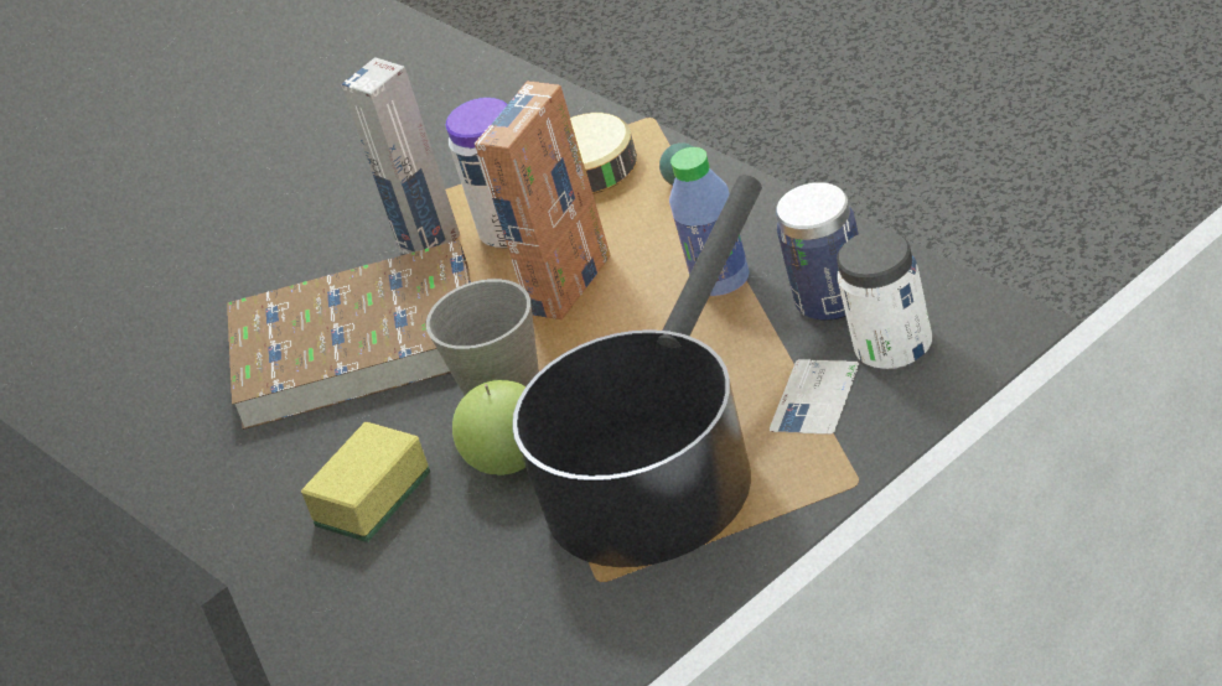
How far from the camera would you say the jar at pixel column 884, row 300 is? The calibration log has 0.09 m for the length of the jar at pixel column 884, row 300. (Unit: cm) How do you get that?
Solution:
True size ≈ 9.0 cm (given)
Edge pixels: (868, 231), (898, 367)
Size in pixels = √((898 − 868)² + (367 − 231)²) = 139 px
Focal length ≈ 2860 px
Distance from the camera = focal length × true size ÷ size in pixels = 2860 × 9.0 ÷ 139 = 185.2 cm
